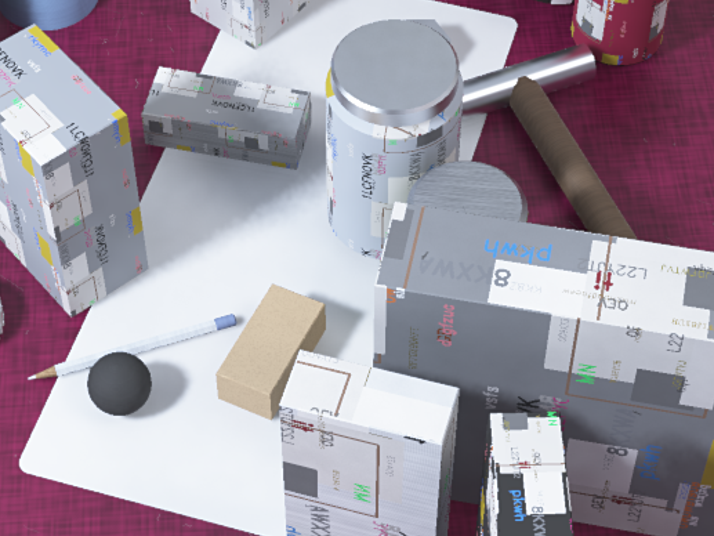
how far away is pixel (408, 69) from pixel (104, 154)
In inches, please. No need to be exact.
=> 8
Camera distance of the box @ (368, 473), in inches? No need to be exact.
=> 41
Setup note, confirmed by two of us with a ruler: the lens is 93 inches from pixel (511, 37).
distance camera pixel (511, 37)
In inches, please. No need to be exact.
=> 93
